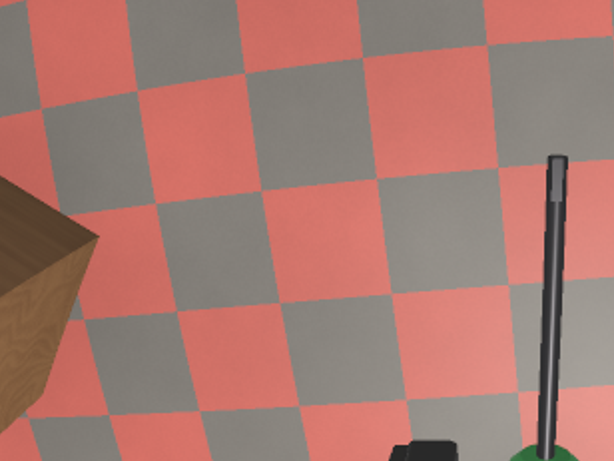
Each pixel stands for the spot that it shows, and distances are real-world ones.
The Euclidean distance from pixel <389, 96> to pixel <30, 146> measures 9.8 cm.
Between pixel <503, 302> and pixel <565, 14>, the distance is 7.1 cm.
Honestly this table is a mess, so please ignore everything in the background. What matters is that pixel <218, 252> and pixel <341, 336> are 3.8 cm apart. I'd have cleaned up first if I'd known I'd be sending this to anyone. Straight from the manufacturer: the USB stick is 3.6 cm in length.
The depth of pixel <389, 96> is 19.6 cm.
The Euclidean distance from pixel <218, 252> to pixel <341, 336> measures 3.8 cm.
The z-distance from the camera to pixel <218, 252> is 21.6 cm.
